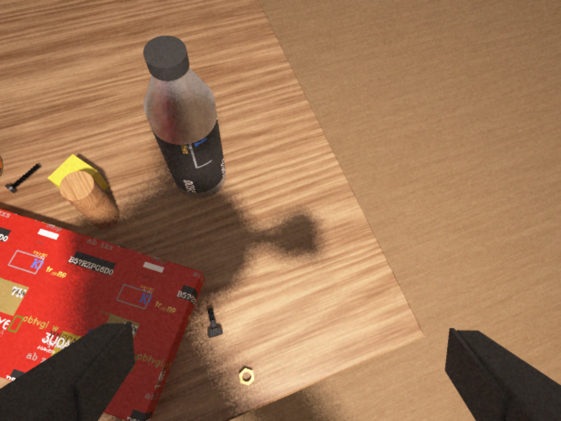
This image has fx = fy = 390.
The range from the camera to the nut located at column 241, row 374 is 359 mm.
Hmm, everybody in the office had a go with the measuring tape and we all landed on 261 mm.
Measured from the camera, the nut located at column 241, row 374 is 261 mm away.
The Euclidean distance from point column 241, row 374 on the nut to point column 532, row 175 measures 1089 mm.
